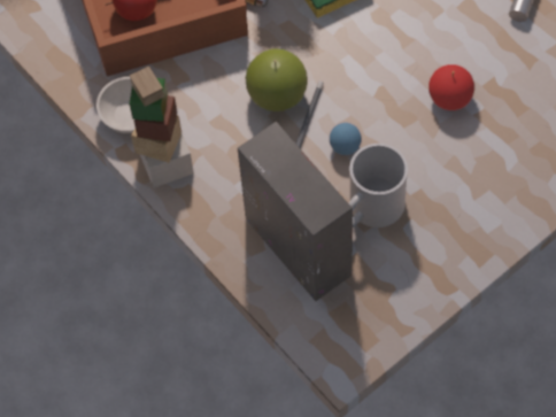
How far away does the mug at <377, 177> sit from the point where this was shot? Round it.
It's 2.1 metres away.
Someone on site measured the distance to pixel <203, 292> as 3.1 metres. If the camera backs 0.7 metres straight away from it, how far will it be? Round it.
Going by the figure you gave, it's 3.8 metres.
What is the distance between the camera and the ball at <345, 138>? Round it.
It's 2.1 metres away.
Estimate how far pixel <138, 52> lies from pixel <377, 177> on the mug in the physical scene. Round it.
0.4 metres
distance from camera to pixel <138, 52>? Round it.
The camera is 2.2 metres from pixel <138, 52>.
